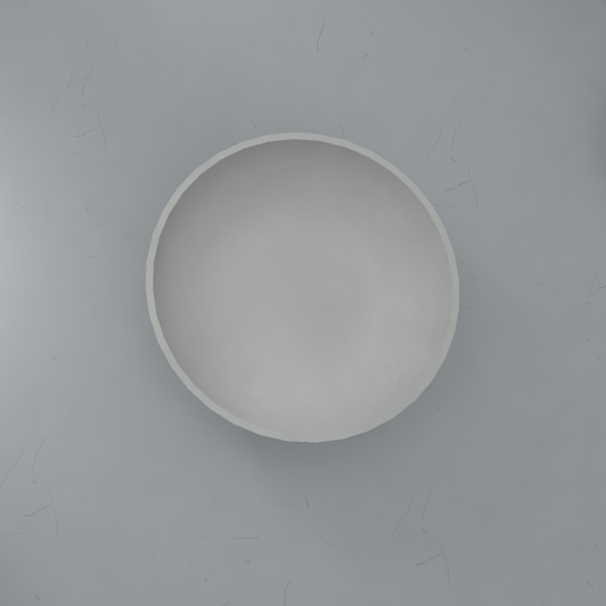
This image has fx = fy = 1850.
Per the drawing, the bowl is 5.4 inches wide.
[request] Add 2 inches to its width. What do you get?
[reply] 7.4 inches
